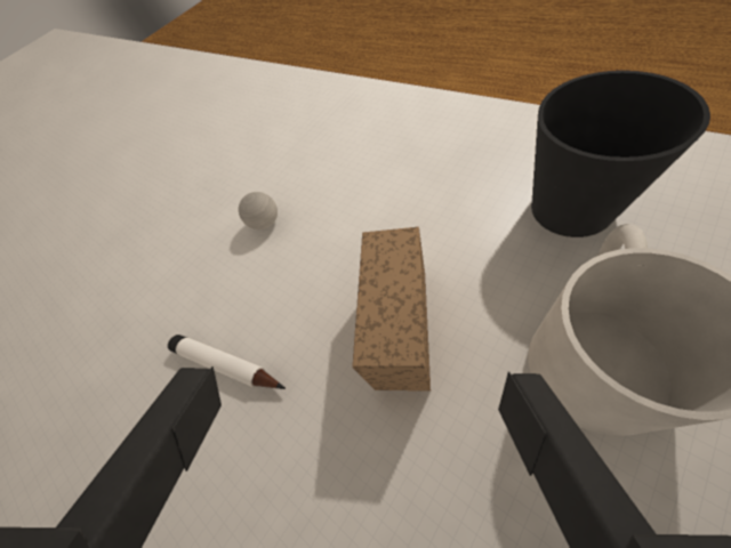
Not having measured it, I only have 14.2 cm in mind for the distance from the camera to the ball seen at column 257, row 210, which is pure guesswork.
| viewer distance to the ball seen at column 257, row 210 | 31.9 cm |
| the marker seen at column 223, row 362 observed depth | 25.9 cm |
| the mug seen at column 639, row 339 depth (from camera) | 21.1 cm |
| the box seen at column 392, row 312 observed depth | 19.2 cm |
